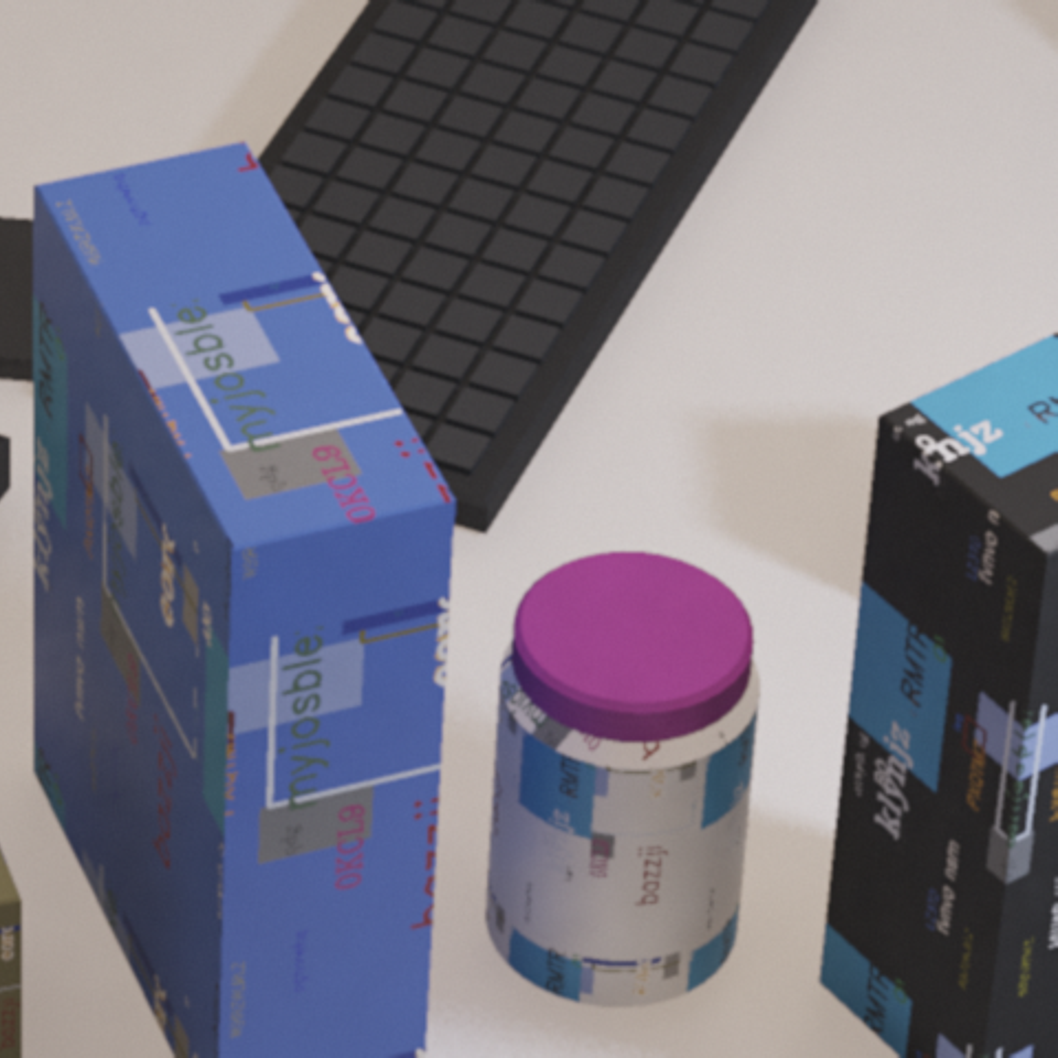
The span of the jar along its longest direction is 0.13 meters.
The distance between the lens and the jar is 1.9 meters.
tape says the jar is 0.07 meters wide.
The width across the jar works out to 0.07 meters.
